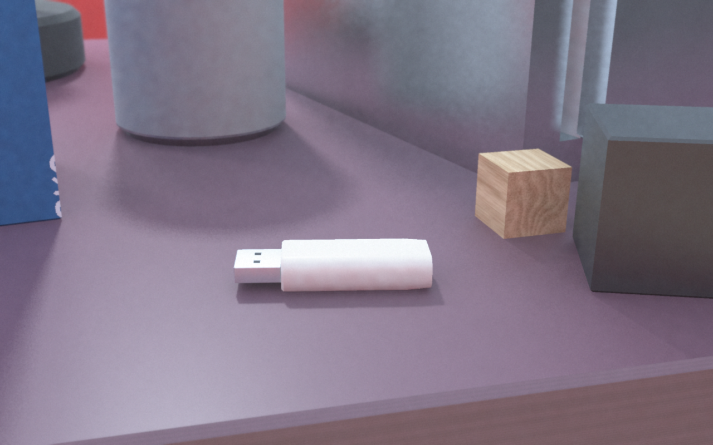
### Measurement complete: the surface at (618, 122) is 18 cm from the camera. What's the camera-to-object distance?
18 cm

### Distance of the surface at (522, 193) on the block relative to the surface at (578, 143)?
about 5.2 cm

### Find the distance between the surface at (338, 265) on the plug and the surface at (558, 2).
about 10.5 cm

